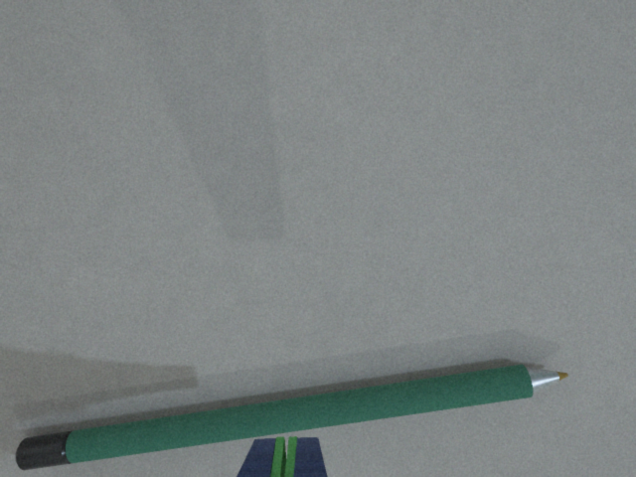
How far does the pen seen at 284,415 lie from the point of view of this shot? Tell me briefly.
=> Roughly 11.2cm.
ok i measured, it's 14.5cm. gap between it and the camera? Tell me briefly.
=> Based on your figure, 14.5cm.
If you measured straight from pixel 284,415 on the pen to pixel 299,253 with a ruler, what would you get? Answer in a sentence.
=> I get 5.1cm.
